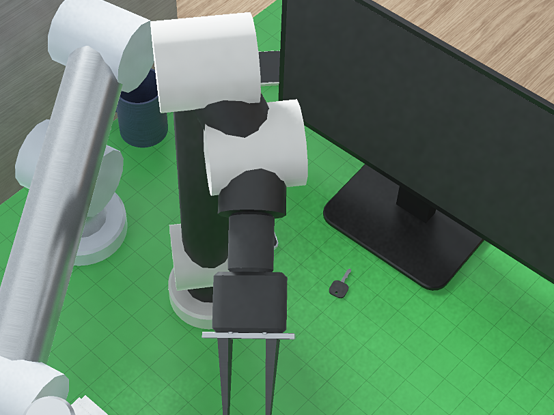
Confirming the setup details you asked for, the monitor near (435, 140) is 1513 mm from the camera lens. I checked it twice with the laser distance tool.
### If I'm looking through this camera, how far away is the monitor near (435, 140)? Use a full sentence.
The camera sees the monitor near (435, 140) at a depth of 1513 mm.

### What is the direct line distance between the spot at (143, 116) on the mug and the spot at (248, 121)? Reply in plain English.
Straight-line distance, the spot at (143, 116) on the mug to the spot at (248, 121): 627 mm.

